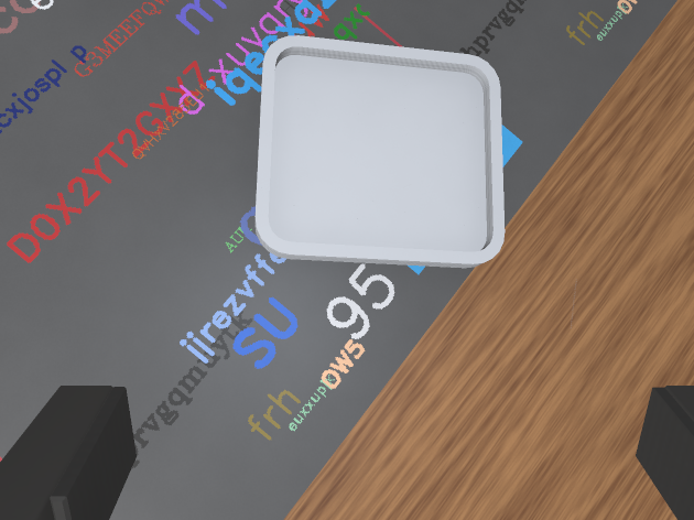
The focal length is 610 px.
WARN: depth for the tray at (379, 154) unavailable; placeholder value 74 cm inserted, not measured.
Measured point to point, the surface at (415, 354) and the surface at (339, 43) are 15.3 cm apart.
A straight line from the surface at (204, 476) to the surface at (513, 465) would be 14 cm long.
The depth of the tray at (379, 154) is 29.5 cm.
